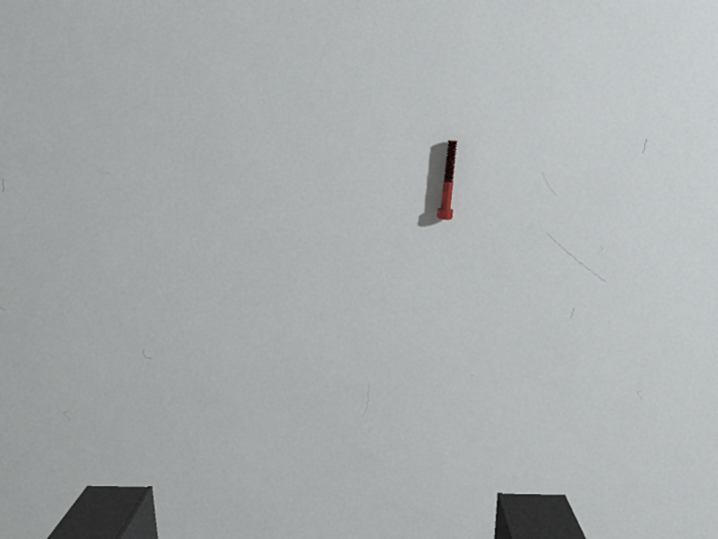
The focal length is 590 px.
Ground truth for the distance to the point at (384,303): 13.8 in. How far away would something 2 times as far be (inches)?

That would be 27.6 in.

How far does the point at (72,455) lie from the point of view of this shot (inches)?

15.3 in from the camera.

